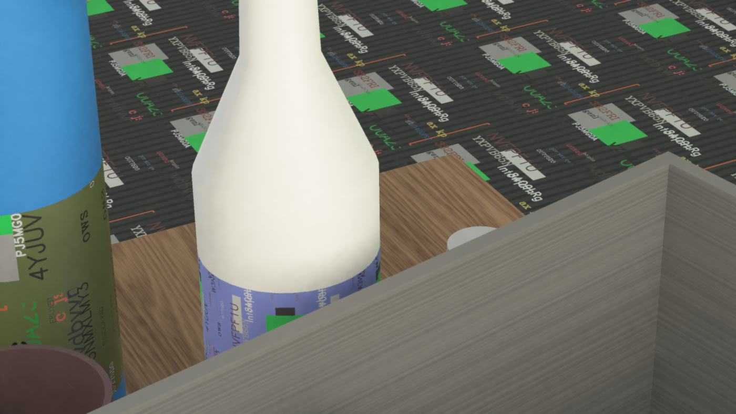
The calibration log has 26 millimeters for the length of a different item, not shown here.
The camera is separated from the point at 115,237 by 2268 millimeters.
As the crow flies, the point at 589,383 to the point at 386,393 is 124 millimeters.
